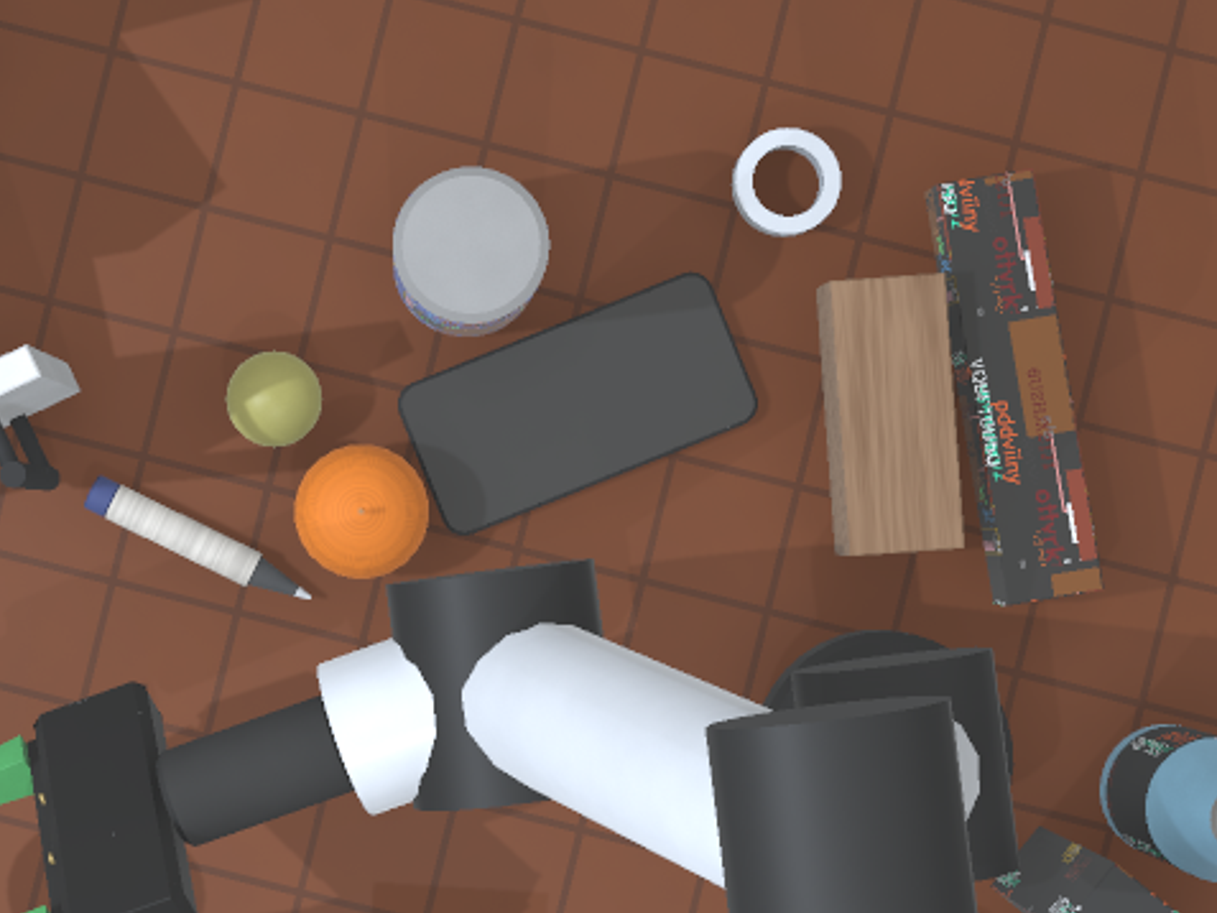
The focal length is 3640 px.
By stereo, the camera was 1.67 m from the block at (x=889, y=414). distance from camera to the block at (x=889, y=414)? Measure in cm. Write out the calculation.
Distance from the camera ≈ 167.0 cm, as given
There's nothing to calculate: the depth is 167.0 cm.
